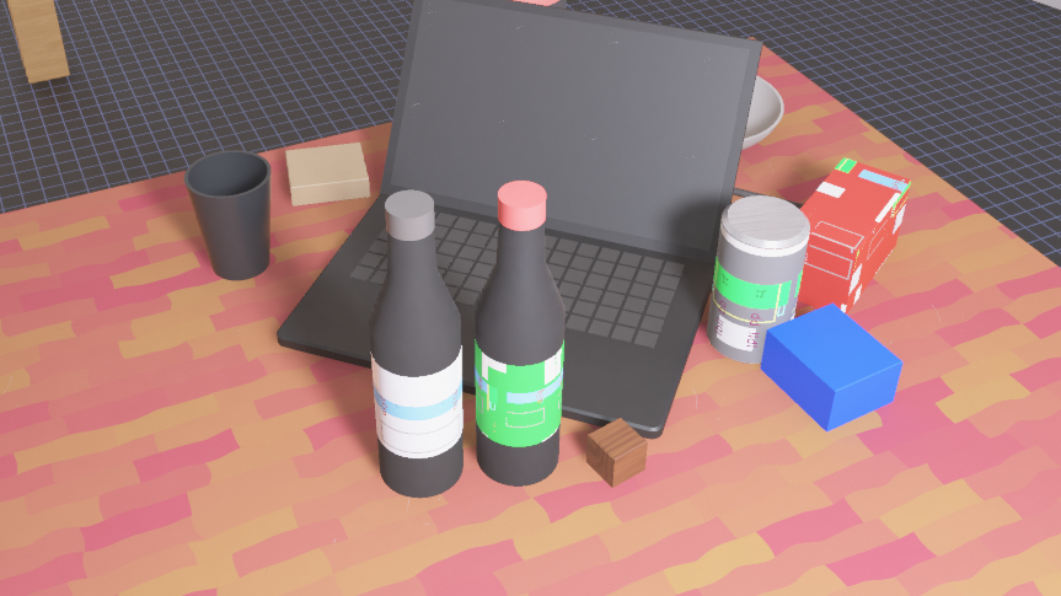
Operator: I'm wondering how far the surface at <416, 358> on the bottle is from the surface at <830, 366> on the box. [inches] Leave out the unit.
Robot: 12.7
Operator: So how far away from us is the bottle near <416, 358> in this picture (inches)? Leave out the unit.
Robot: 31.5
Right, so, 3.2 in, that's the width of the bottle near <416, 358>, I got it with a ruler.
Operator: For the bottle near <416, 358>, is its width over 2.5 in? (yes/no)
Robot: yes
